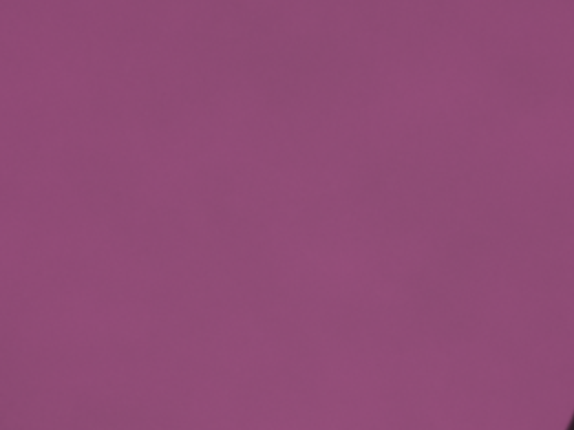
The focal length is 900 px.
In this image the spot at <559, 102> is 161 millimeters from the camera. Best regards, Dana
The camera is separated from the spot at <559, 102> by 161 millimeters.
